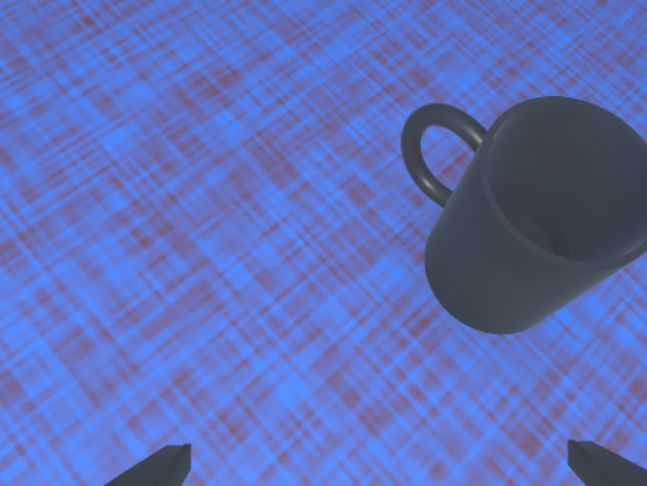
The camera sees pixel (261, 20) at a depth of 36.4 cm.
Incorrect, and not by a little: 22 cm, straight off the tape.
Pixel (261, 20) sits 22 cm from the camera.
